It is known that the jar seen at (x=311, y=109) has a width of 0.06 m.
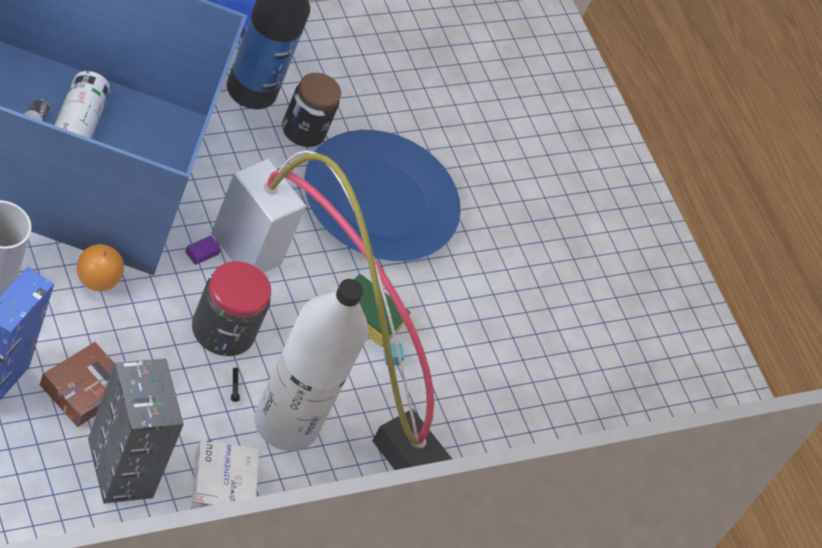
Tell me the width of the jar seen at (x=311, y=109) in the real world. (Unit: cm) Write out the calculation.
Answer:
True size ≈ 6.0 cm (as stated)
So the width is 6.0 cm.
